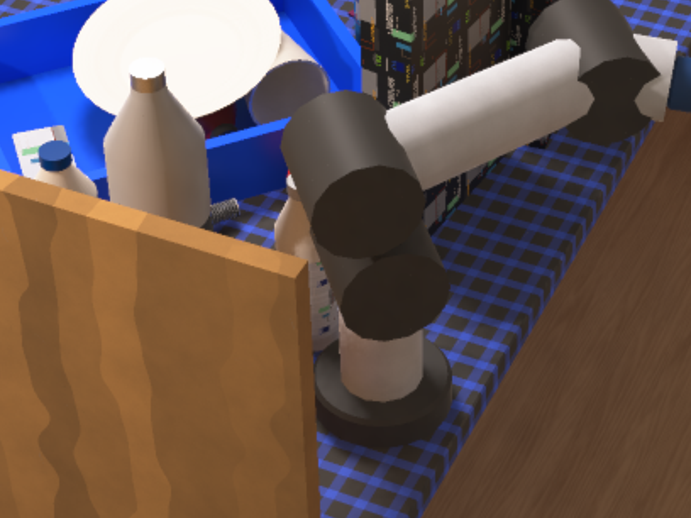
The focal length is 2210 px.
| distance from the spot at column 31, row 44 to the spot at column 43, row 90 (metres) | 0.05 |
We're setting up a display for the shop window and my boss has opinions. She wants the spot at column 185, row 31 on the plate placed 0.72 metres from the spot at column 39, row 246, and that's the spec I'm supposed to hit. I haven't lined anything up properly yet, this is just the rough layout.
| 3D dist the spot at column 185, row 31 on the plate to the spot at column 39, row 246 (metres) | 0.78 |
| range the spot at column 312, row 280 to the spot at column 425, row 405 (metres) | 0.16 |
